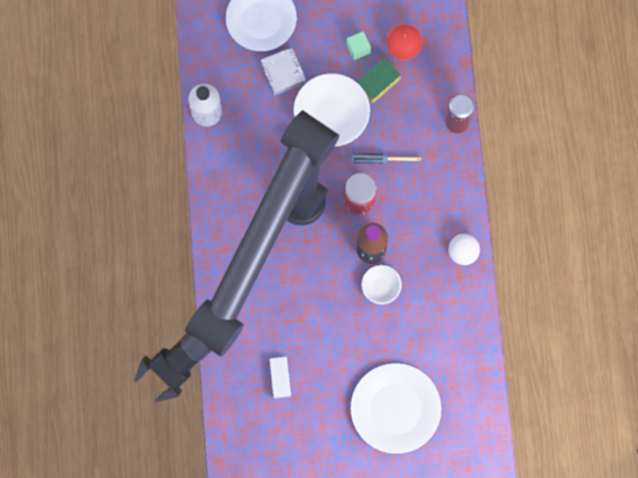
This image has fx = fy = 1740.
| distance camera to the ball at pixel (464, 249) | 3.73 meters |
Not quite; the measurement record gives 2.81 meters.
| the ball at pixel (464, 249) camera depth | 2.81 meters |
